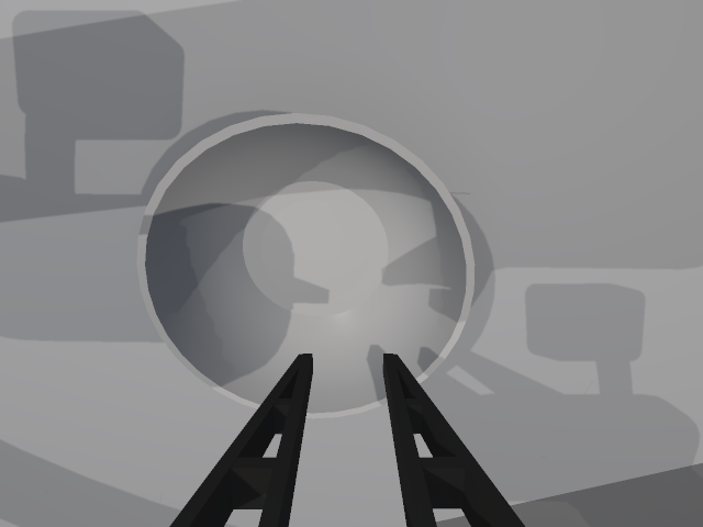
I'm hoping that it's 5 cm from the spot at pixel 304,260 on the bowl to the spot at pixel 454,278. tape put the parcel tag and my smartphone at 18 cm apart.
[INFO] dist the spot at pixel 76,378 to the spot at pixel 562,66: 27.6 cm
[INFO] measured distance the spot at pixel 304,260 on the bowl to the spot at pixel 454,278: 6.8 cm
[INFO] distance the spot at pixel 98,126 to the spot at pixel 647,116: 22.3 cm
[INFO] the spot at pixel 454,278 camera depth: 15.9 cm
